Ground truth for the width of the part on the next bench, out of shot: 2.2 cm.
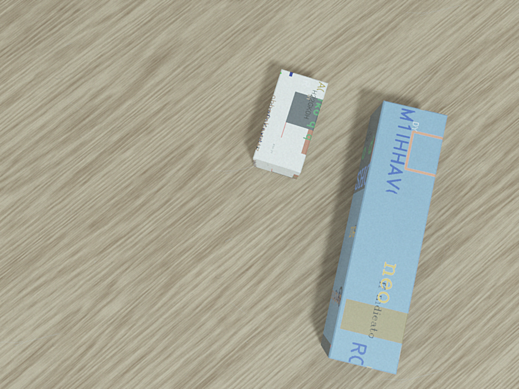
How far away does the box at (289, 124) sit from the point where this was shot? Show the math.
Actual size: about 3.3 cm
Endpoints: (266, 117), (312, 131)
Apparent size = sqrt((312 - 266)^2 + (131 - 117)^2) = 48 px
Focal length: about 450 px
Depth = focal length * actual size / apparent size = 450 * 3.3 / 48 = 30.9 cm
